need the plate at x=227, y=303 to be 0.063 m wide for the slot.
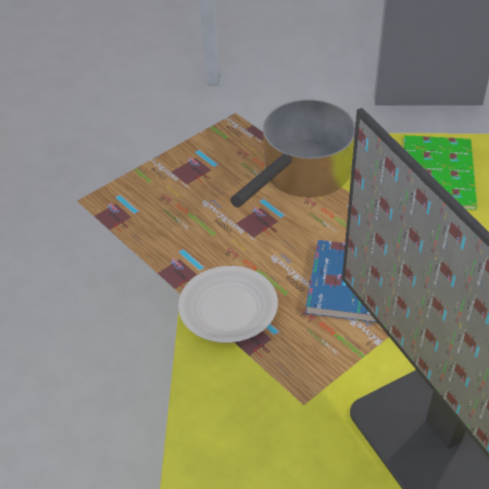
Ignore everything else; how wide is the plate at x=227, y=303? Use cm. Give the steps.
Distance from the camera: about 129.6 cm
Endpoints: (178, 304), (277, 304)
Apparent size = 277 - 178 = 99 px
Focal length: about 790 px
Real size = distance from the camera * apparent size / focal length = 129.6 * 99 / 790 = 16.2 cm
